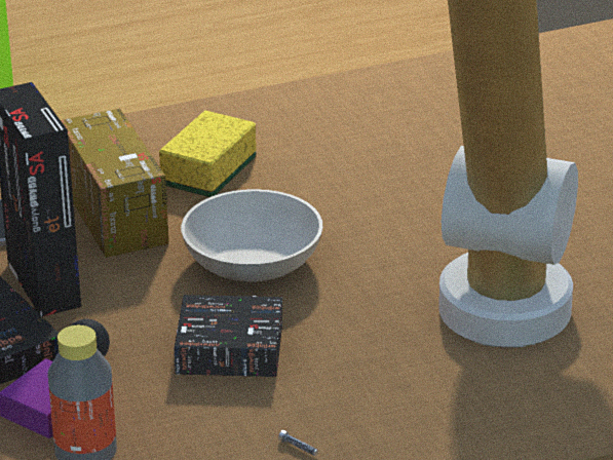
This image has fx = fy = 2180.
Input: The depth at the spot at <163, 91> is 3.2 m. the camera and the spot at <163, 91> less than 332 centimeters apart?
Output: Yes.
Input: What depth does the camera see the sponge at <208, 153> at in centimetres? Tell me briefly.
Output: The sponge at <208, 153> has a depth from the camera of 188 centimeters.
